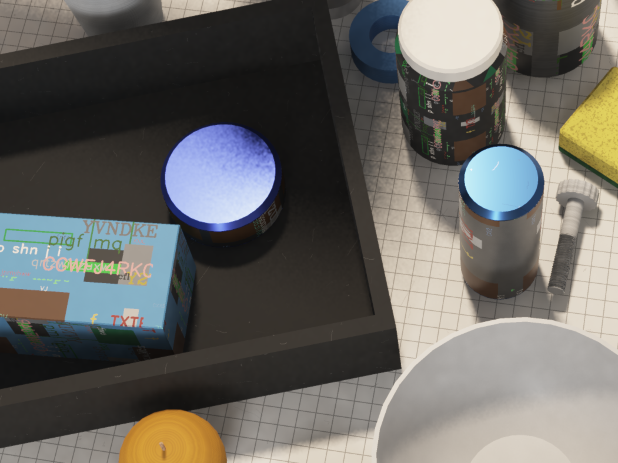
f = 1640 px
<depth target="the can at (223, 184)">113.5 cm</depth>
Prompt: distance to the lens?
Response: According to the information above, 113.5 cm.

